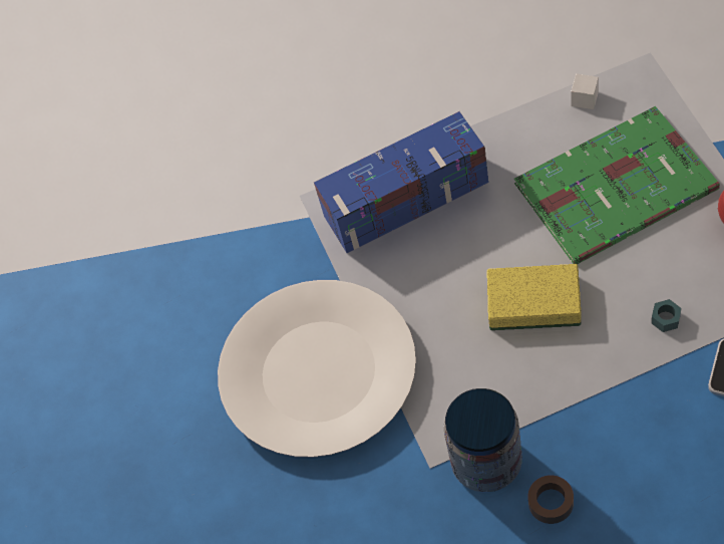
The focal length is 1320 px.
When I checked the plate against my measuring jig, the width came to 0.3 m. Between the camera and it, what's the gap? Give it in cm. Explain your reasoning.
Real size = 30.0 cm (your figure)
Edge pixels: (226, 409), (408, 326)
Size in pixels = √((408 − 226)² + (409 − 326)²) = 200 px
Distance = focal length × real size / size in pixels = 1320 × 30.0 / 200 = 198.0 cm
